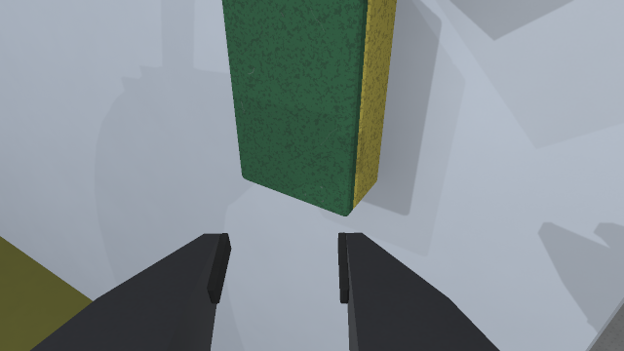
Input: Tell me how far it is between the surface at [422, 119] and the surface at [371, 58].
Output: About 44 millimeters, straight-line.
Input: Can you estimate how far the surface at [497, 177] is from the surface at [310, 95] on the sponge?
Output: Looks like 93 millimeters.
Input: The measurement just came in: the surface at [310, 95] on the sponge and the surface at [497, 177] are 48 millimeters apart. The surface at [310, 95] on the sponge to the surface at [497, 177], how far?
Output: No need to estimate: it's 48 millimeters.
